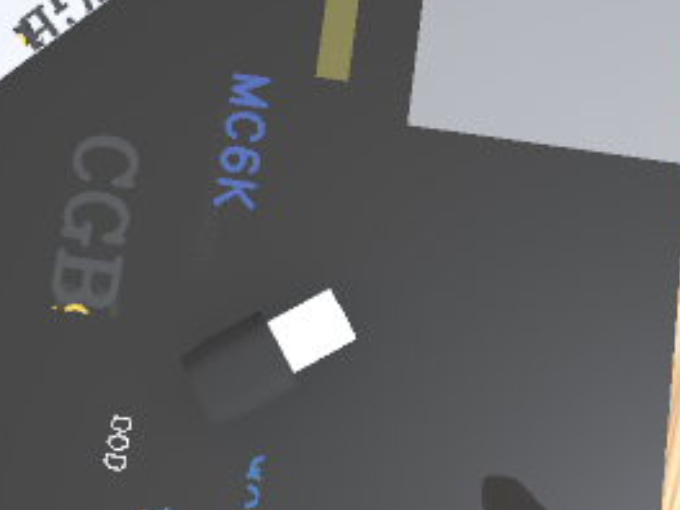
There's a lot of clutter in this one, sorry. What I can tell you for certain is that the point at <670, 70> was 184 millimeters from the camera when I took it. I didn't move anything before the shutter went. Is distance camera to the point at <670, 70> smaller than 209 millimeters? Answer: yes
